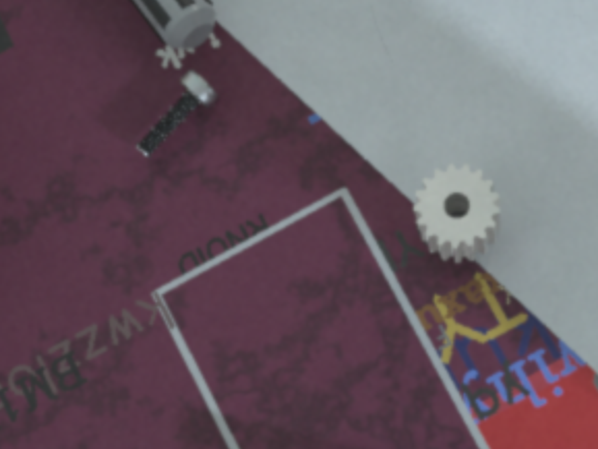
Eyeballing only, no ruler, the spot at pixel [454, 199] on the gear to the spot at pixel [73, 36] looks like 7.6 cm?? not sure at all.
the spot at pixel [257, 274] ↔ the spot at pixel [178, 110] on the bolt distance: 4.9 cm
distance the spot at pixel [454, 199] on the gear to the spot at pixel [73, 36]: 12.1 cm
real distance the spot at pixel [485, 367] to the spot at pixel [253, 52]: 10.9 cm
